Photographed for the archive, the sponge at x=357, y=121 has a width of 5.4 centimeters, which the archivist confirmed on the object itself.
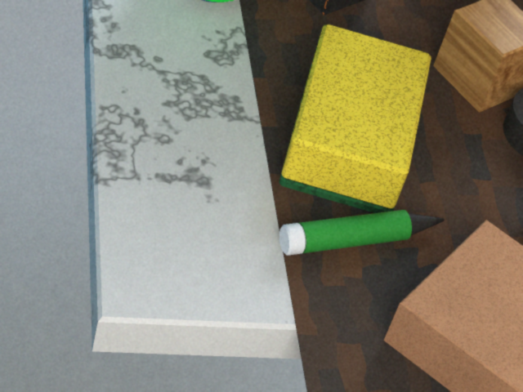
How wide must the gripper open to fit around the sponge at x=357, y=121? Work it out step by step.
Physical size = 5.4 cm (your figure)
So the width is 5.4 cm.
